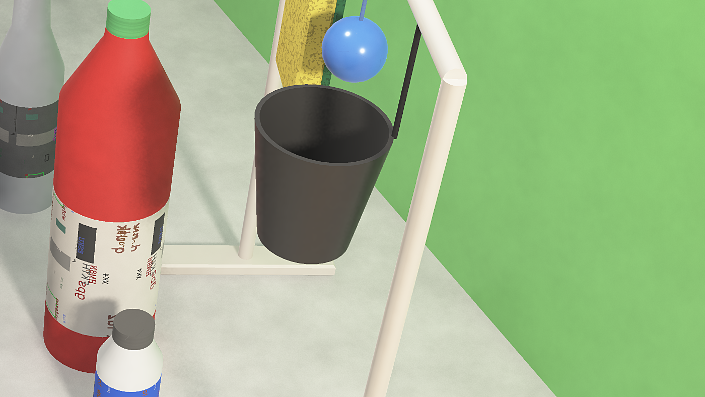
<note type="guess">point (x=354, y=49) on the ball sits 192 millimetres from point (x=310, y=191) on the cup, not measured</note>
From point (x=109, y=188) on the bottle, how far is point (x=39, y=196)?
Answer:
~268 millimetres.
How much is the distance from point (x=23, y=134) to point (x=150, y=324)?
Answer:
~282 millimetres.
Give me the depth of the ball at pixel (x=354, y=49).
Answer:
~940 millimetres.
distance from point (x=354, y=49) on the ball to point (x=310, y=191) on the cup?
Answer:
~128 millimetres.
